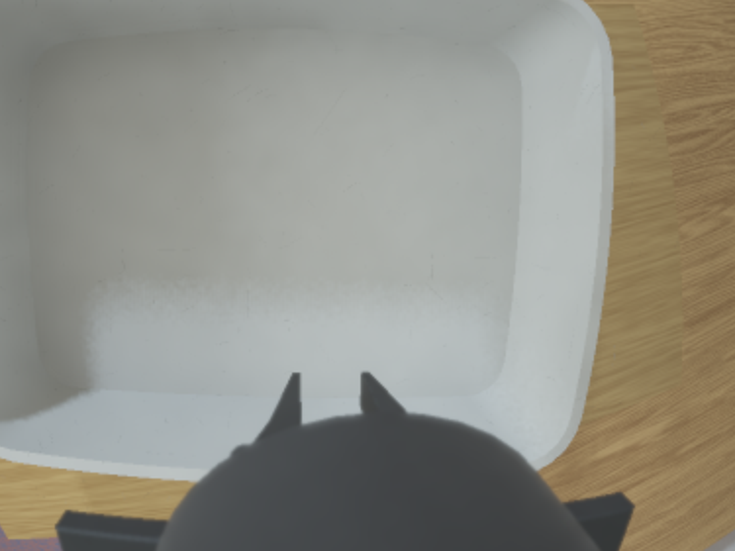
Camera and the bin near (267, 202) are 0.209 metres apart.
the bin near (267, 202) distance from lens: 0.209 metres
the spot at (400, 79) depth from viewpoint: 0.209 metres
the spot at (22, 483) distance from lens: 0.214 metres
